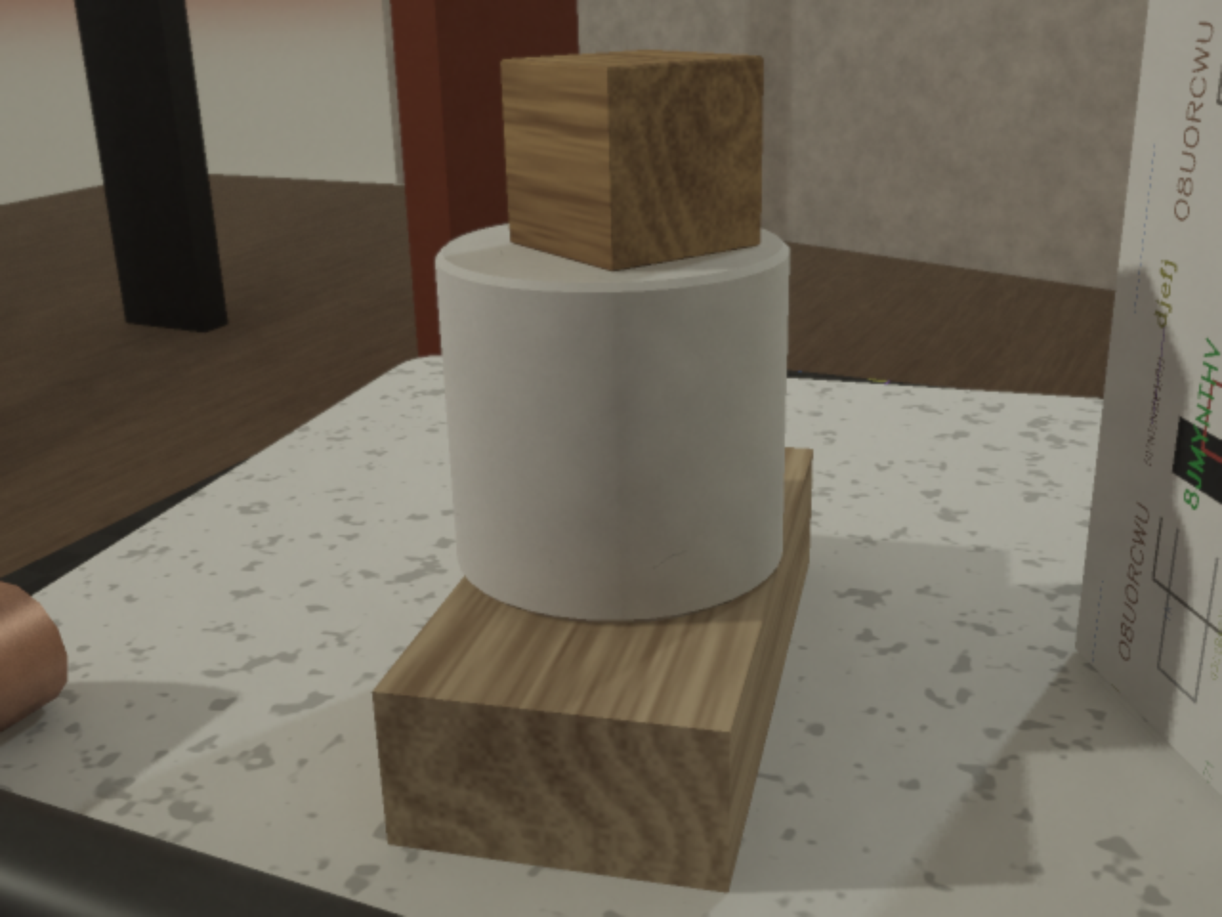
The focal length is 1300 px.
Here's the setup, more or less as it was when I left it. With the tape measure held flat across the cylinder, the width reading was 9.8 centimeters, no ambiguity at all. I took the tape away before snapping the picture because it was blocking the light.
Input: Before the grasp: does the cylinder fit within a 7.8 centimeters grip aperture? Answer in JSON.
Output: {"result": false}
